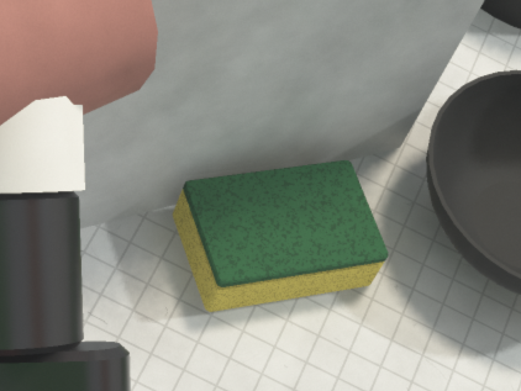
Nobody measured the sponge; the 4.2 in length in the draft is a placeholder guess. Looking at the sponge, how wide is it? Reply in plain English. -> The true width of the sponge is 3.1 in.
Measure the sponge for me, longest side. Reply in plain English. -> The true length of the sponge, not its pixel size, is 4.6 in.
